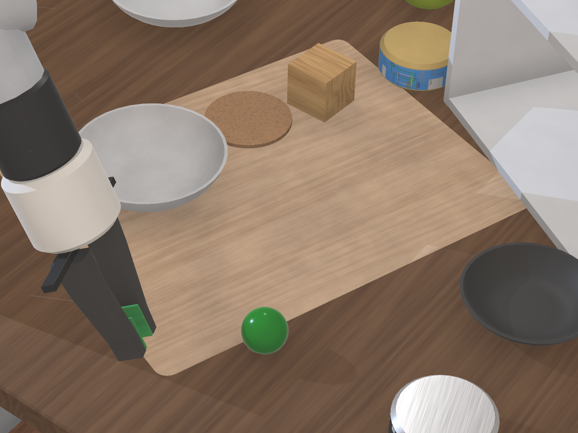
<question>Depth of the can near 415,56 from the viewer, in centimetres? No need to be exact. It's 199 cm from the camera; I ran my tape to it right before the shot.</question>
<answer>199 cm</answer>
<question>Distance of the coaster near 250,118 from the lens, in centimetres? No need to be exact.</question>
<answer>194 cm</answer>
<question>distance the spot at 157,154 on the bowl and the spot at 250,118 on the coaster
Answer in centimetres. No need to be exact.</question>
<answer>15 cm</answer>
